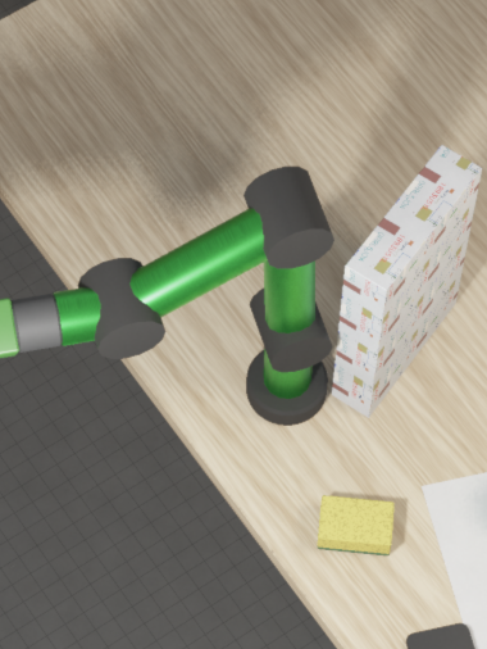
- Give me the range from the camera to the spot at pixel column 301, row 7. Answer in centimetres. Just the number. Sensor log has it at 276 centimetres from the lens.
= 276
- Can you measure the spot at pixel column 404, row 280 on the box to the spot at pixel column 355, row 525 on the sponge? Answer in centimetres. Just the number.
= 28
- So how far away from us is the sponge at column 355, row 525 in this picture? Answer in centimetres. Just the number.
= 239
